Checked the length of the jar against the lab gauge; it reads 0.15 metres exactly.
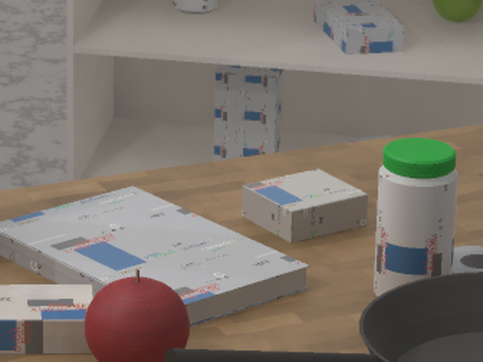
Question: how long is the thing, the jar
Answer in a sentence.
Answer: The true length of the jar, not its pixel size, is 0.15 metres.

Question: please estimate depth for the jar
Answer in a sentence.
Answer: Measured from the camera, the jar is 2.97 metres away.

